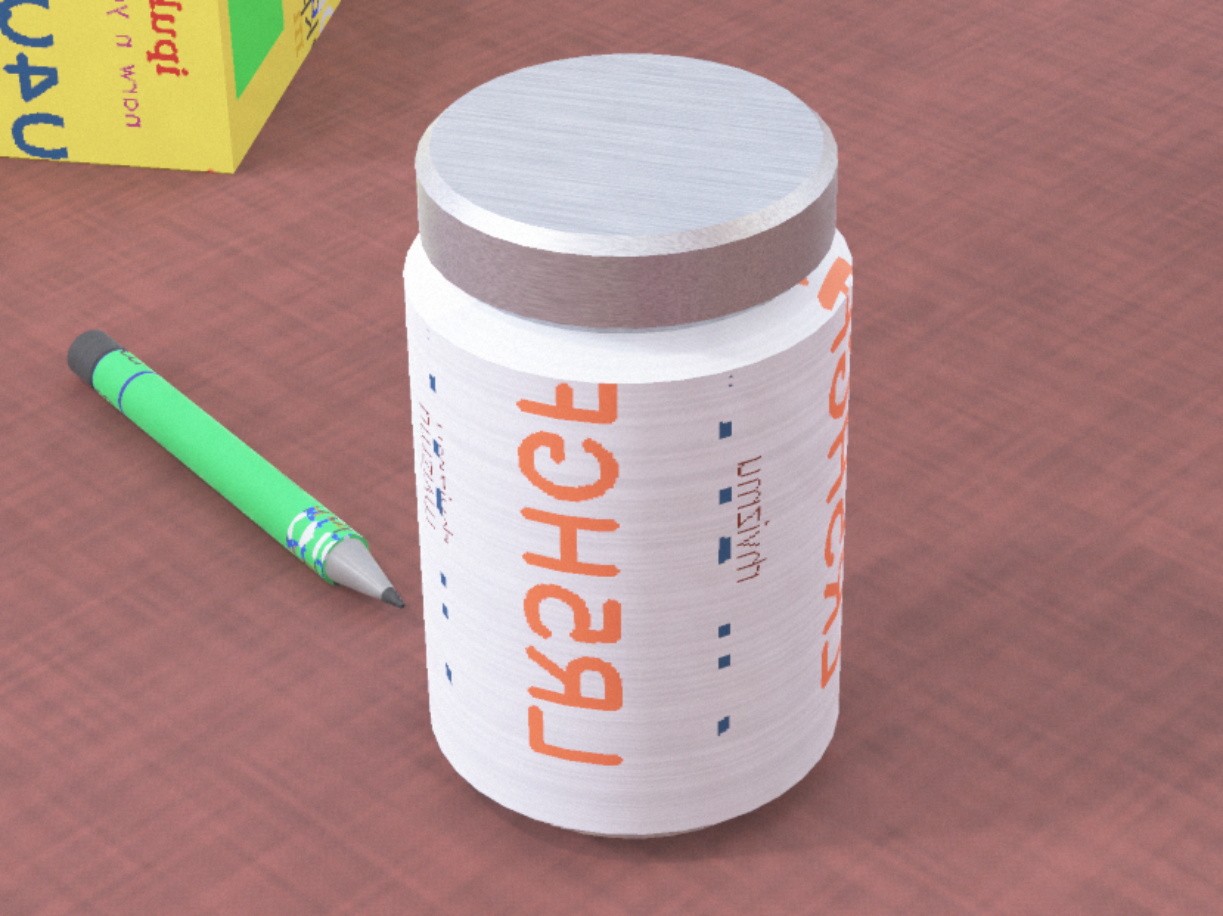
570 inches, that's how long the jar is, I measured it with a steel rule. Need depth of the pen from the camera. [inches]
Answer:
It's roughly 20 inches from the lens.
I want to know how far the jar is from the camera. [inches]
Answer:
15.4 inches.
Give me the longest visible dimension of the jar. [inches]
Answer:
That 570 inches doesn't fit this picture. I'd estimate 4.5 inches.
